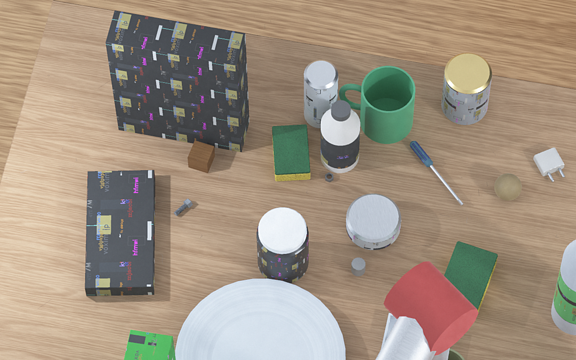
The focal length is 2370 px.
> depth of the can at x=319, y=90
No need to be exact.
Roughly 366 centimeters
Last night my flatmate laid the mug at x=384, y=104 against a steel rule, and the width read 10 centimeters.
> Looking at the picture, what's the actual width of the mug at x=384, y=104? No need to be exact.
10 centimeters
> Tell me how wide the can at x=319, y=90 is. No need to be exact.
Roughly 5 centimeters
